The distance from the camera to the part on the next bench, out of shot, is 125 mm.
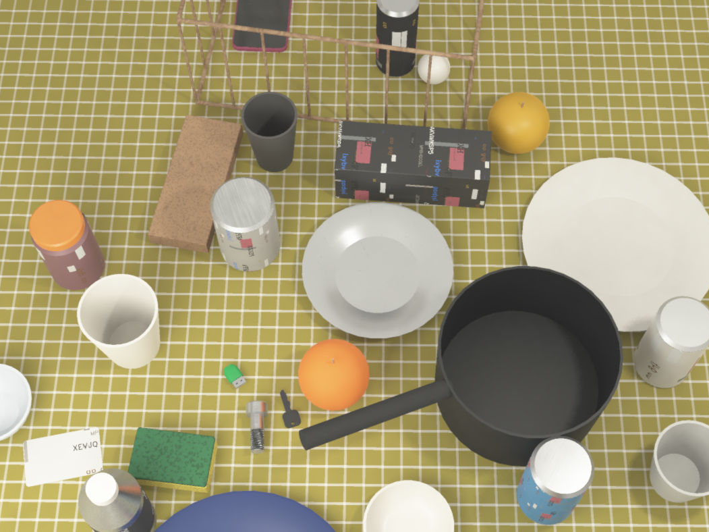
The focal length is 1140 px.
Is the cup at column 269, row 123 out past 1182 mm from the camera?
Yes.
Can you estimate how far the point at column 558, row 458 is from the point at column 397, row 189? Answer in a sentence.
The segment joining the point at column 397, row 189 and the point at column 558, row 458 has a length of 410 mm.
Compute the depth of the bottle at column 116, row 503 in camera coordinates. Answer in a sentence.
The z-distance from the camera to the bottle at column 116, row 503 is 1154 mm.
